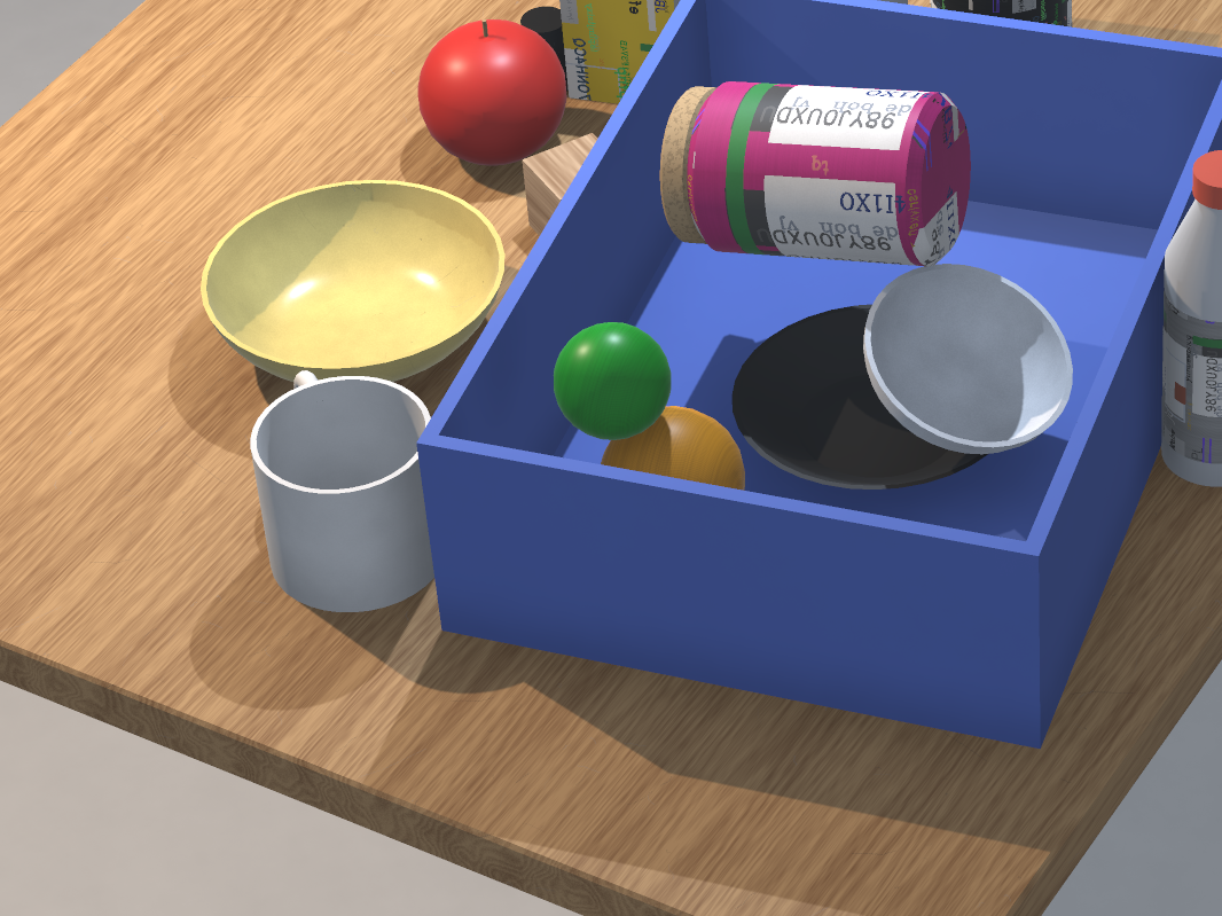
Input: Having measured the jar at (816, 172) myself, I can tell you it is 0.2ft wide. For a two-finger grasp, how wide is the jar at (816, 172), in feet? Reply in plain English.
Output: 0.2ft wide.
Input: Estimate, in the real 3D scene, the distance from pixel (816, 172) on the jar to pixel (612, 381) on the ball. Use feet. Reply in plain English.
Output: 0.4ft
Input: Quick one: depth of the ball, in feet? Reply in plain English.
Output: That's 4.6ft.
